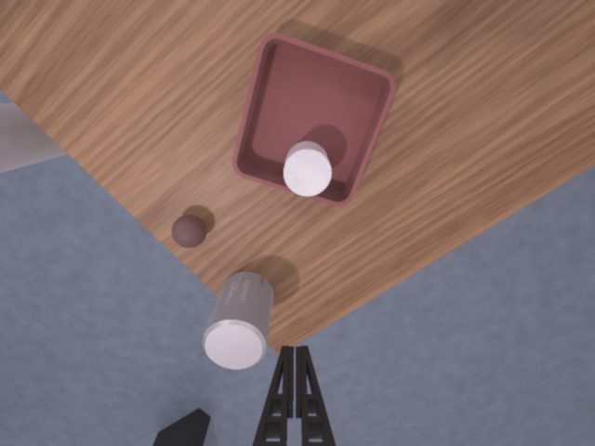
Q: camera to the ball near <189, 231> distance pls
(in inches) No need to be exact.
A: 15 inches
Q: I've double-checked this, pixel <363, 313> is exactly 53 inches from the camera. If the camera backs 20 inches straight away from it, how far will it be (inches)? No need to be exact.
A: 73 inches
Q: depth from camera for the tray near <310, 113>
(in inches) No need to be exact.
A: 15 inches
